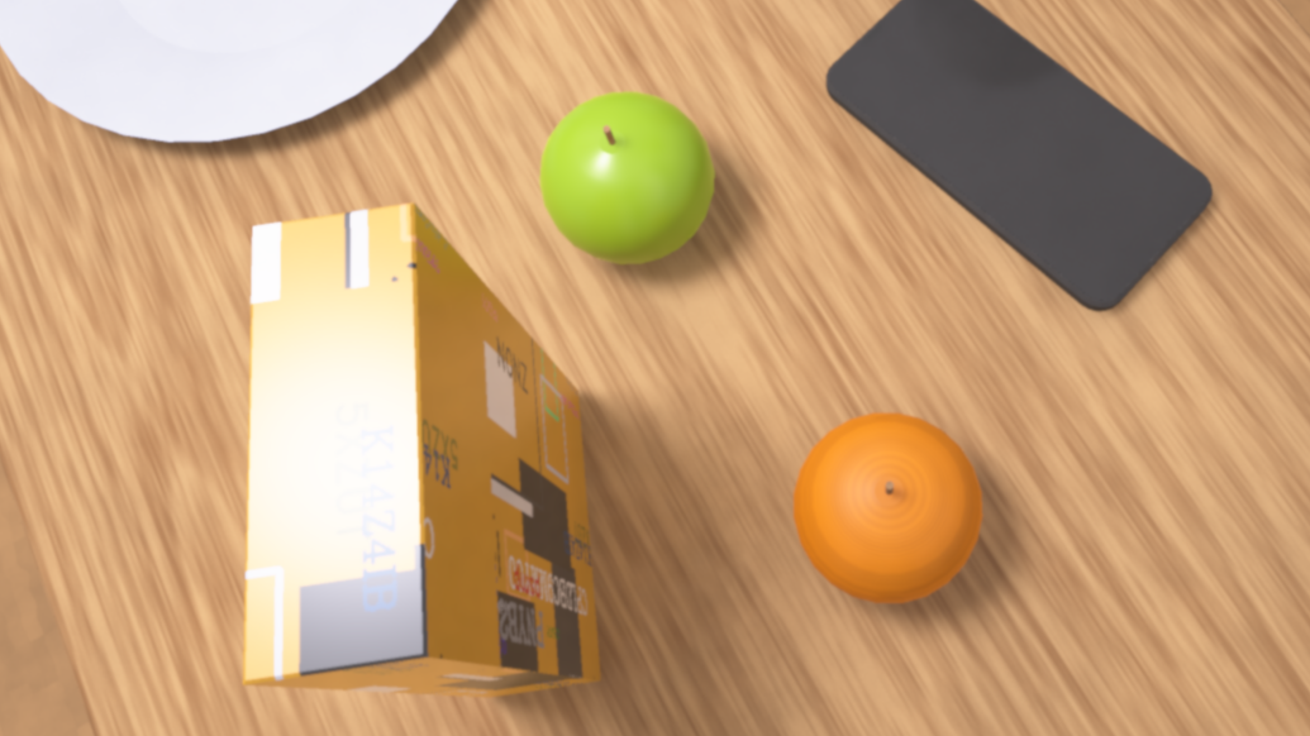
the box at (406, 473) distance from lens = 25.8 centimetres.
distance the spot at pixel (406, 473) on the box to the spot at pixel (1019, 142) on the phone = 28.2 centimetres.
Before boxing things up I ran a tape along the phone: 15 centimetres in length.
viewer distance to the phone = 47.5 centimetres.
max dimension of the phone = 15 centimetres.
